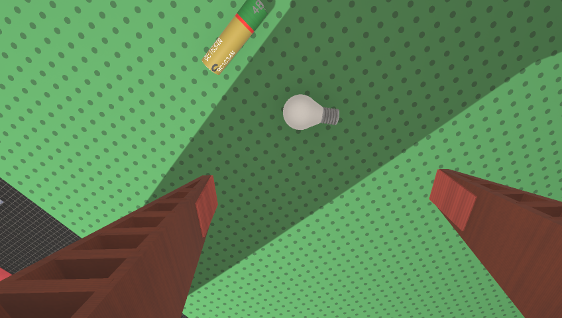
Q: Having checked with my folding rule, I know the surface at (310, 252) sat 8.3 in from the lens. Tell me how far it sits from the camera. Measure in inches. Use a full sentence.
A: The scene depth at the surface at (310, 252) is 8.3 in.
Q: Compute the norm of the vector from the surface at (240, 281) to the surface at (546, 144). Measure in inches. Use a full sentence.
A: In the real scene, the surface at (240, 281) and the surface at (546, 144) are separated by 10.9 in, point to point.
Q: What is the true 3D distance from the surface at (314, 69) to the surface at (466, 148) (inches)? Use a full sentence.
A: As the crow flies, the surface at (314, 69) to the surface at (466, 148) is 5.1 in.
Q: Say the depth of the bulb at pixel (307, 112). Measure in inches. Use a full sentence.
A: Along the camera's viewing axis, the bulb at pixel (307, 112) is 5.4 in out.
